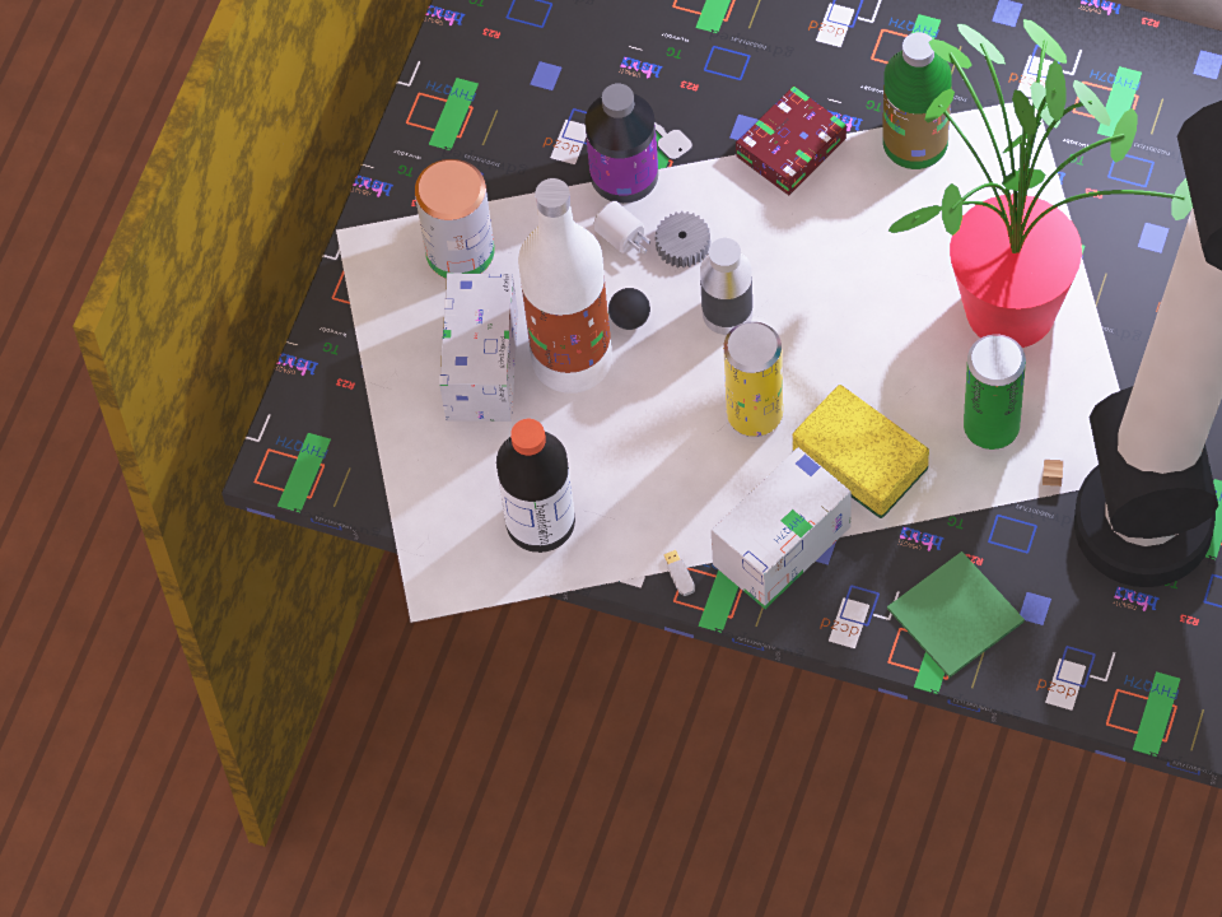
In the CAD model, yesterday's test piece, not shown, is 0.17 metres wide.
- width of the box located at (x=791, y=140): 0.09 metres
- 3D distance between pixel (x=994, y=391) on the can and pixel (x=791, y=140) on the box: 0.38 metres
